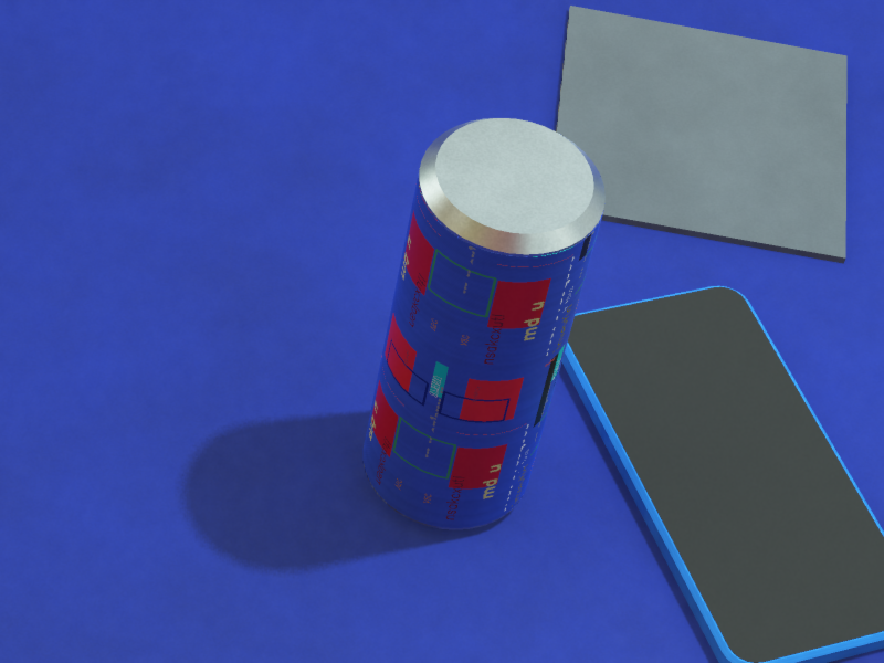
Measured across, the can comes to 5.2 centimetres.
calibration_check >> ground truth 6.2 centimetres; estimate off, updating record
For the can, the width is 6.2 centimetres.
